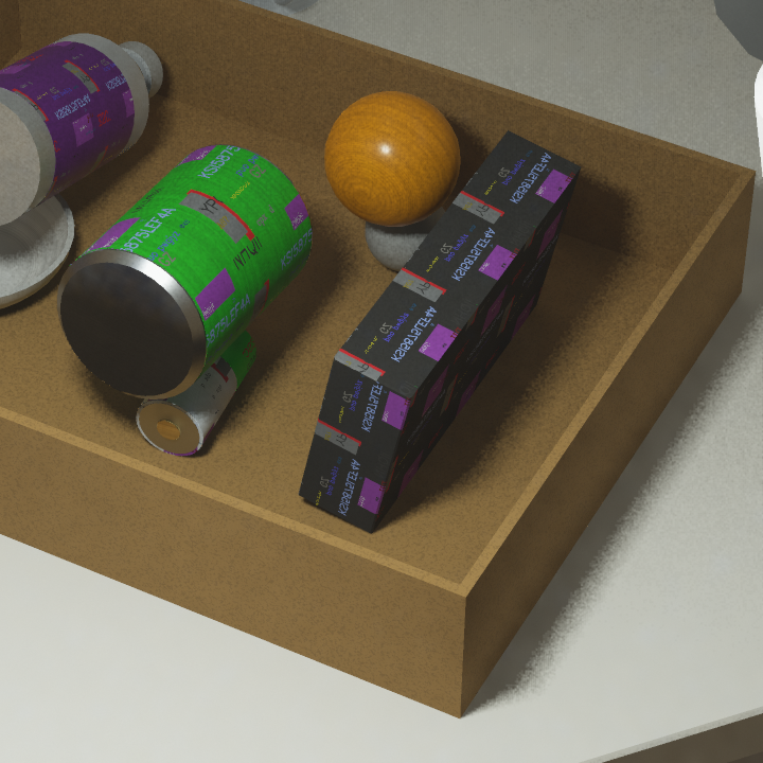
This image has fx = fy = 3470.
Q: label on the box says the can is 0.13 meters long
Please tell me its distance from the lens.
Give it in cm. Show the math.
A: Real span = 13.0 cm (given)
Endpoints: (87, 368), (283, 172)
Span in the image = √((283 − 87)² + (368 − 172)²) = 277 px
Distance from the camera = focal length × real span / span in the image = 3470 × 13.0 / 277 = 162.9 cm
